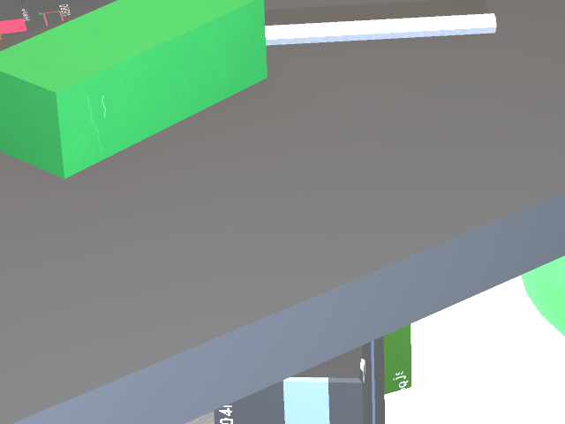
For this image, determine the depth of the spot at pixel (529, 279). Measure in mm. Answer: 859 millimeters
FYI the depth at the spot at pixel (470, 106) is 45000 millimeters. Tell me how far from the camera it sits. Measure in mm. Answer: I think there's been a mix-up: it looks like 494 millimeters, not 45000 millimeters.
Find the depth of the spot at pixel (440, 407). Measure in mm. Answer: 819 millimeters
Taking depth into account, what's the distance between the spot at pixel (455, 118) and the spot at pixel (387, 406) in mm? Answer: 347 millimeters
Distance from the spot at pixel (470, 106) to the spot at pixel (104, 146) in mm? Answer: 87 millimeters
